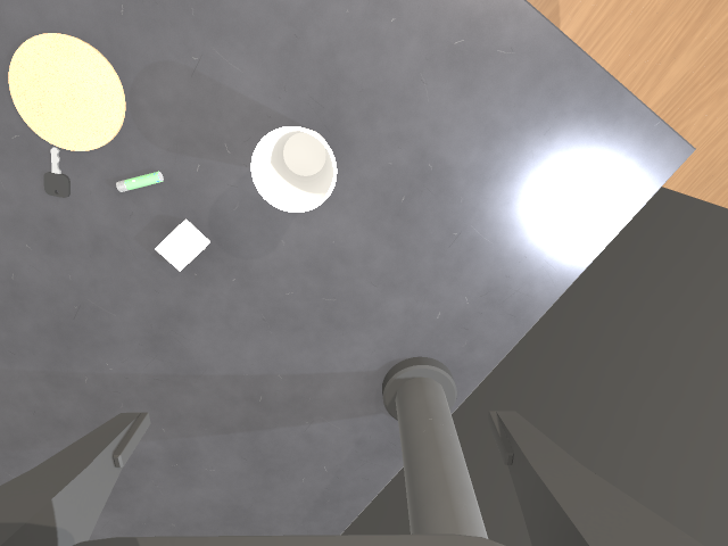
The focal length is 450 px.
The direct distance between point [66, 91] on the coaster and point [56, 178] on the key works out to 3 inches.
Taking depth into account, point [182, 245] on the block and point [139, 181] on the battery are 3 inches apart.
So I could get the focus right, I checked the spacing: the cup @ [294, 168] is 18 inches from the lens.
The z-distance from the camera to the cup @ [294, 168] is 18 inches.
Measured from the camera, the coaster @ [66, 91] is 17 inches away.
